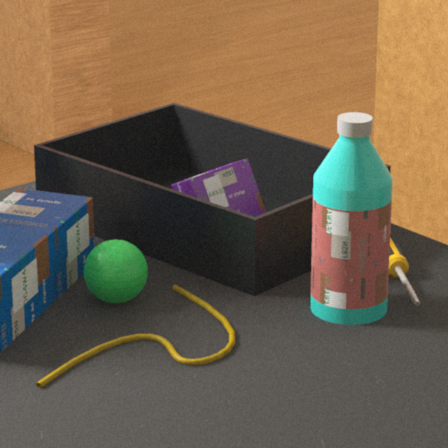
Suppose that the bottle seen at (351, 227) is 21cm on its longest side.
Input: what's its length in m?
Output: 0.21 m
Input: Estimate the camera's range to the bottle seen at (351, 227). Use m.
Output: 1.49 m
